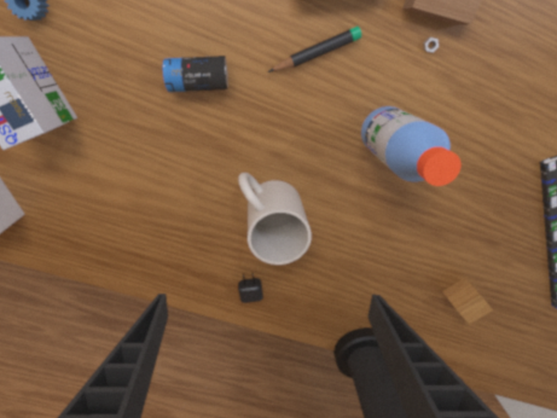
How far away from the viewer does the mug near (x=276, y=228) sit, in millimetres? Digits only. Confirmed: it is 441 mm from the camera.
441

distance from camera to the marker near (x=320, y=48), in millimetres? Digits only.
343

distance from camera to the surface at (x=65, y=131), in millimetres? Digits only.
371

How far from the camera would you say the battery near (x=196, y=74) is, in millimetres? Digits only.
325

